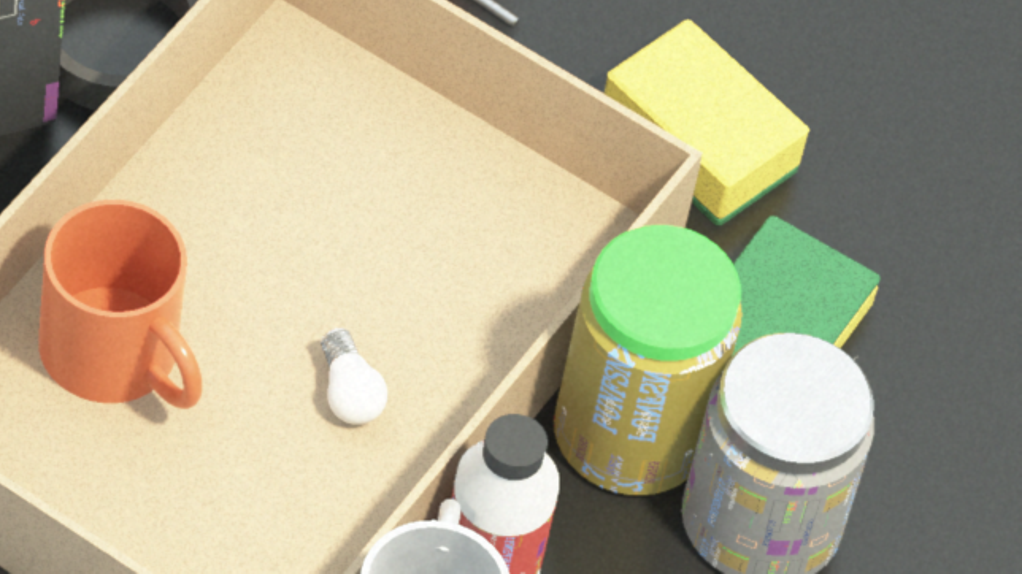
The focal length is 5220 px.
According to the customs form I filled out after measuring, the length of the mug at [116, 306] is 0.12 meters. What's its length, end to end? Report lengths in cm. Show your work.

Actual size ≈ 12.0 cm, as given
No estimate is needed, so the answer is 12.0 cm.
